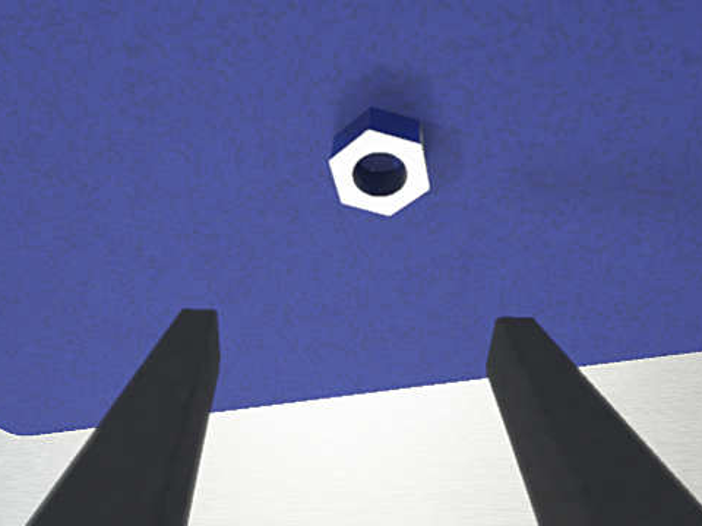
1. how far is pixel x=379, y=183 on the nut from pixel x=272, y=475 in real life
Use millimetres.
~213 mm
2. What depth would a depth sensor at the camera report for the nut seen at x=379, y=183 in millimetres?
That's 186 mm.
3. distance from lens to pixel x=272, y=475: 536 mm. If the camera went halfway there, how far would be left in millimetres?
It works out to 268 mm.
